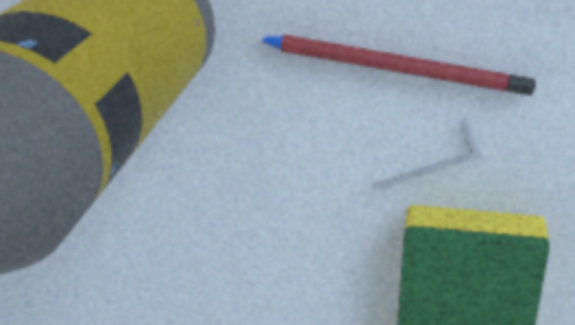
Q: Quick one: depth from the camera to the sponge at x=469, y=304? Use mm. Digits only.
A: 387
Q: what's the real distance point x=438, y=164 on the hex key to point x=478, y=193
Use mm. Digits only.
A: 27
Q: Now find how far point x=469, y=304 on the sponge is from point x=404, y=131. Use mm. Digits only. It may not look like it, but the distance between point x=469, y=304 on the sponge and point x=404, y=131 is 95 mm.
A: 95
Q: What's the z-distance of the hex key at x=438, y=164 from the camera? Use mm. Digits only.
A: 379
